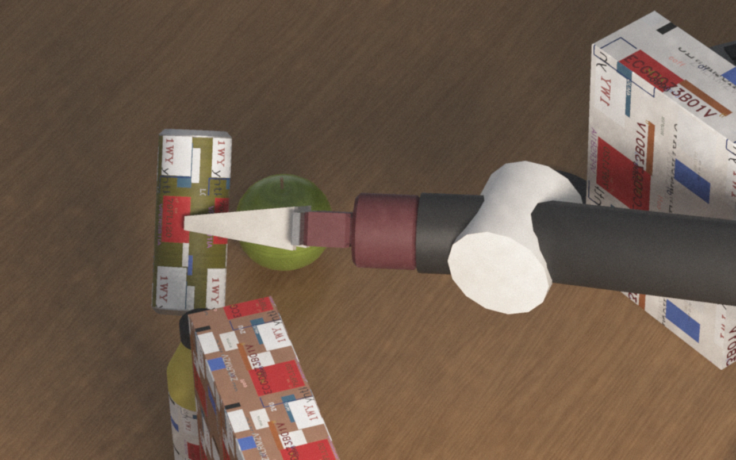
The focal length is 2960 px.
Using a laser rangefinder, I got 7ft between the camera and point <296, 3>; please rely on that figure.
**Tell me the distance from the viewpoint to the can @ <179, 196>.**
6ft

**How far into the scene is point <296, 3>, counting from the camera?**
7ft

